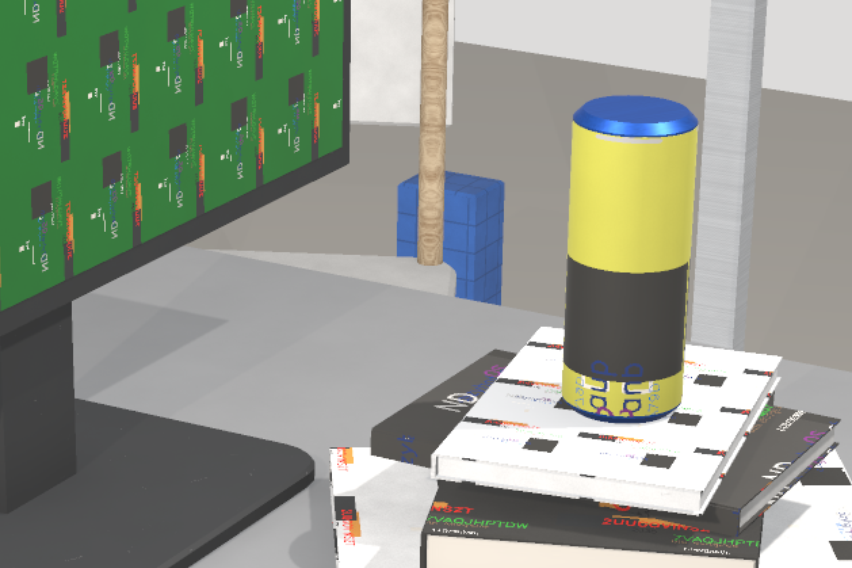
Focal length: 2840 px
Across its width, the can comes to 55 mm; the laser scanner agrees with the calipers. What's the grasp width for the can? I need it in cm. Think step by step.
Physical size = 5.5 cm (given)
Answer: 5.5 cm
